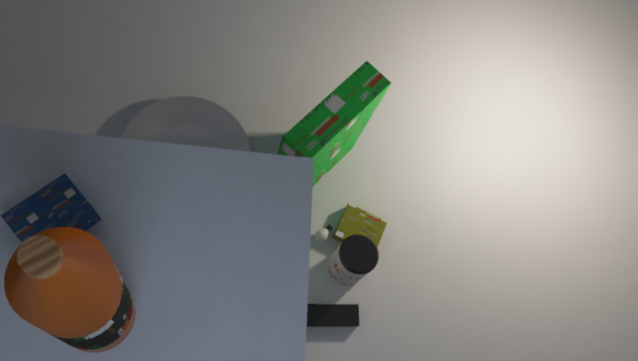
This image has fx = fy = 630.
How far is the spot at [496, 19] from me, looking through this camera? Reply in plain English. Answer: Along the camera's viewing axis, the spot at [496, 19] is 151 centimeters out.
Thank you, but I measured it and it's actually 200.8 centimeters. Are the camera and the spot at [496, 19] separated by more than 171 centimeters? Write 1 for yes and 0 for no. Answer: 1
